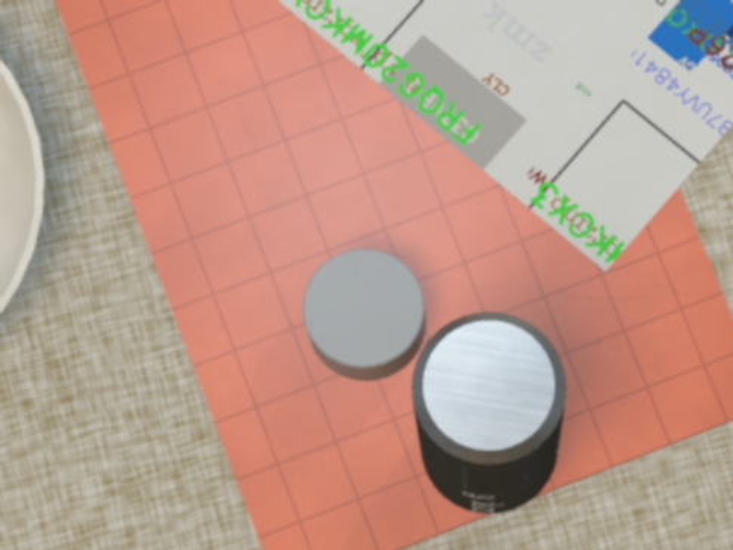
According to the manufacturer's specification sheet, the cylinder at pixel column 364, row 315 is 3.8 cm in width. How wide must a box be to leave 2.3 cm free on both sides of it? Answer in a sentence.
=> Going by the figure you gave, it's 8.4 cm.
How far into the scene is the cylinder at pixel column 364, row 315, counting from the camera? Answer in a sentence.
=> The camera is 91.6 cm from the cylinder at pixel column 364, row 315.
